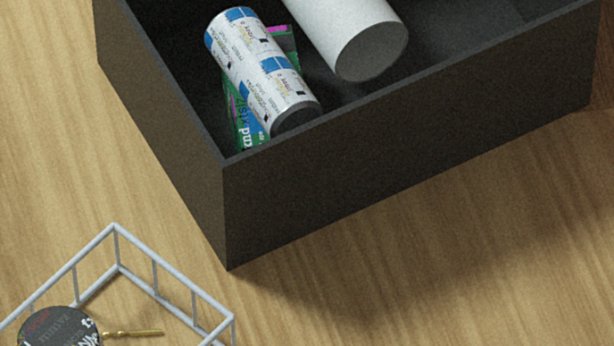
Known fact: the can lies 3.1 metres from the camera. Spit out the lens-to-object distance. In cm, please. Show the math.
Depth = 310.0 cm (your figure)
So the depth is 310.0 cm.
